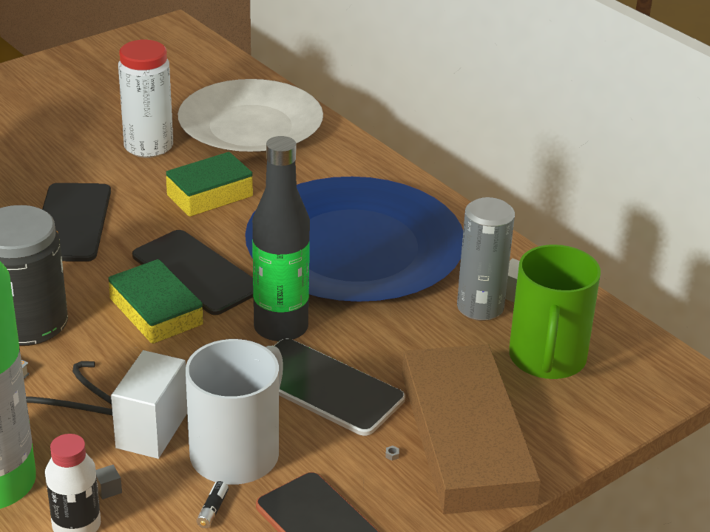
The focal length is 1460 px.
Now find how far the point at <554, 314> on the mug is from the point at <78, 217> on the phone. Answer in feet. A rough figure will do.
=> 2 feet
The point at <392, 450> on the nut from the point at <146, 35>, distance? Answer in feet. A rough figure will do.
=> 3 feet
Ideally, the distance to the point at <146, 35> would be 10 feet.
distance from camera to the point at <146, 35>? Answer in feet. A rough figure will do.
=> 7 feet
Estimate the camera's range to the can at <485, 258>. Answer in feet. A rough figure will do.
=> 5 feet
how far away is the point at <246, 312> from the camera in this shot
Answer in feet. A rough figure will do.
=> 5 feet
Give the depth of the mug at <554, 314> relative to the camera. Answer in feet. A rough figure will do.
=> 5 feet
